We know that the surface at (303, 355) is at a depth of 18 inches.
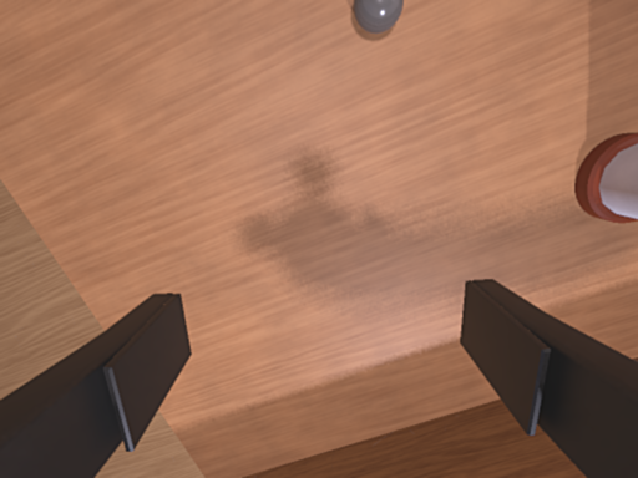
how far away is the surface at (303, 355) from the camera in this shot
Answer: 18 inches
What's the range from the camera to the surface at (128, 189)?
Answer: 15.4 inches
